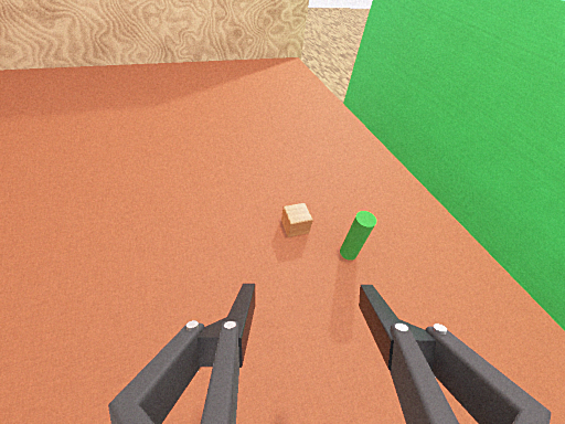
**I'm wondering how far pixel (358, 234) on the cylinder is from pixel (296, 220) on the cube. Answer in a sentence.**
The distance is about 87 millimetres.

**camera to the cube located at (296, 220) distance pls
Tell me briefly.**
About 389 millimetres.

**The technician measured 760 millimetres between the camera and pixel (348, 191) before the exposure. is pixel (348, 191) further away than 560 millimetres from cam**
yes

